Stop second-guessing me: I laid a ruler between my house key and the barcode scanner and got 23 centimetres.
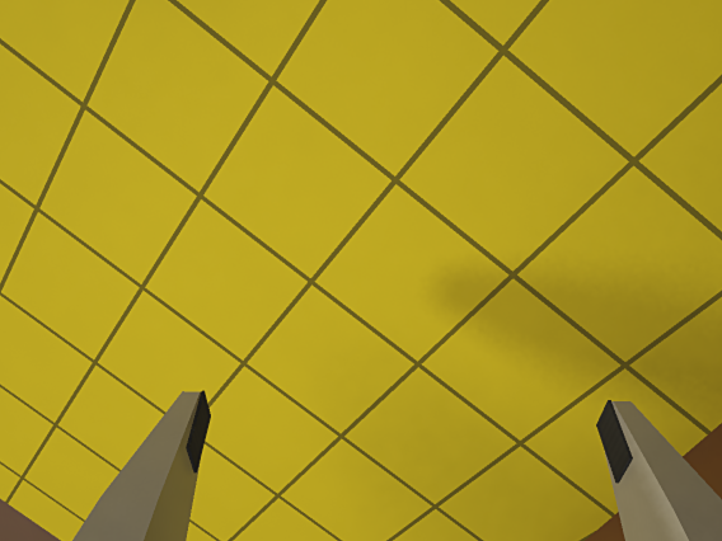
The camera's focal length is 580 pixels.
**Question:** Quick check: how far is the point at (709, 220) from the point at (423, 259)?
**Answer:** approximately 7.3 centimetres

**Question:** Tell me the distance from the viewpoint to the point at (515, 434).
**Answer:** approximately 18.7 centimetres

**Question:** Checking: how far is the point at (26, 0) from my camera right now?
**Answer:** approximately 16 centimetres

